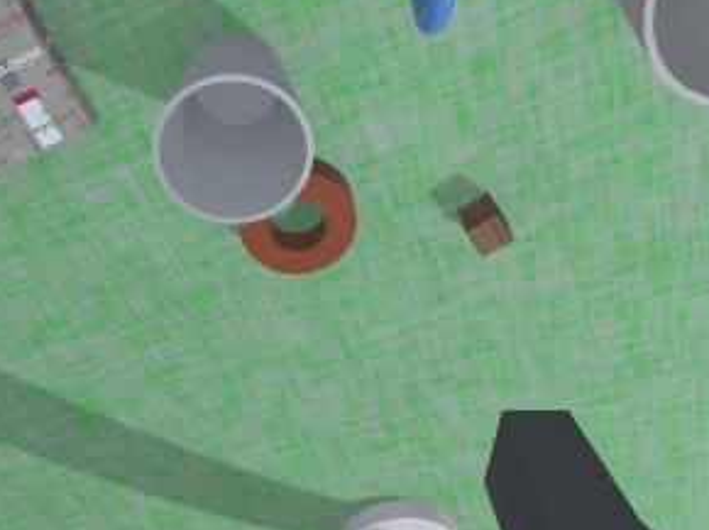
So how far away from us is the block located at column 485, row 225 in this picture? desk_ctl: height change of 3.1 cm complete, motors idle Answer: 44.4 cm
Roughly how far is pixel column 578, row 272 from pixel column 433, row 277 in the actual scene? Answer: 8.2 cm
